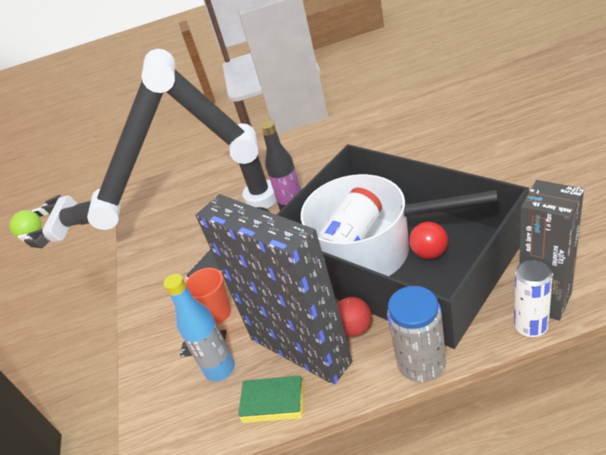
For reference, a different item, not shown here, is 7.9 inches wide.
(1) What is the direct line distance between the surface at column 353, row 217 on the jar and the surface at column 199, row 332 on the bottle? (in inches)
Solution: 14 inches
